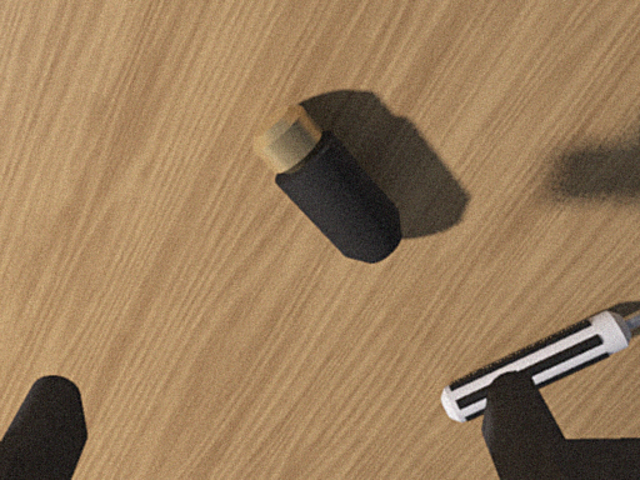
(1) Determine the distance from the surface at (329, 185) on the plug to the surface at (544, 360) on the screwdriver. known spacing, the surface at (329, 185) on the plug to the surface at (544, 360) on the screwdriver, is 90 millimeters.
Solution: 90 millimeters.
